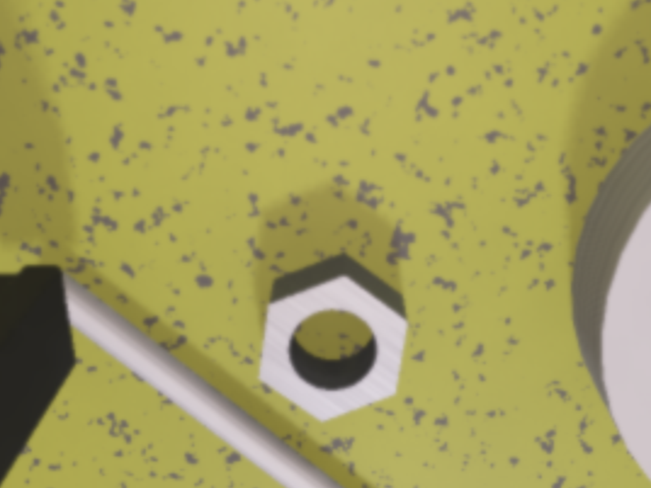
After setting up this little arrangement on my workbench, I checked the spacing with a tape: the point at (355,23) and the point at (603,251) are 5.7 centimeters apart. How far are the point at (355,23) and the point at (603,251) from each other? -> I get 5.7 centimeters.
